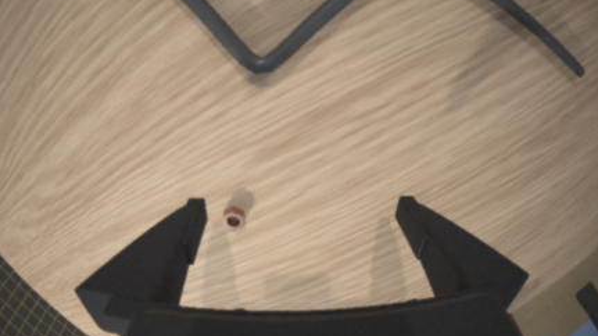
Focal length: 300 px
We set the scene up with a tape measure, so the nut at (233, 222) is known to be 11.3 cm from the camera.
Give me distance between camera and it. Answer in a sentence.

You said it's 11.3 cm.

